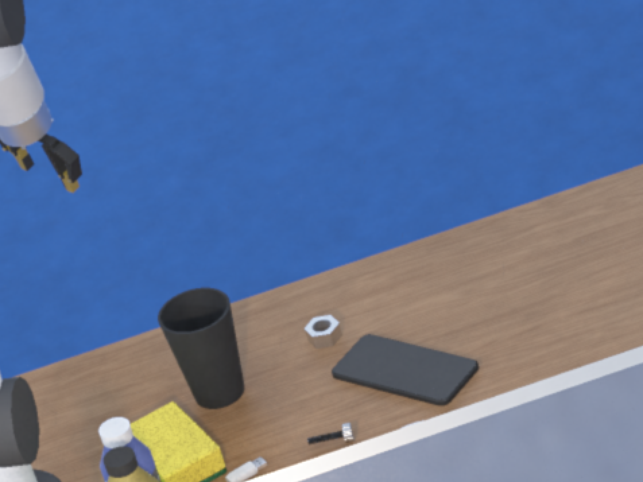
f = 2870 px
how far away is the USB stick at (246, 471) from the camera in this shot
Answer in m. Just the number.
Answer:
2.83
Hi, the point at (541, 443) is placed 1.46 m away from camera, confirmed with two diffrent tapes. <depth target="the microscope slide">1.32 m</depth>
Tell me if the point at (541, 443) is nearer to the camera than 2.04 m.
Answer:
yes
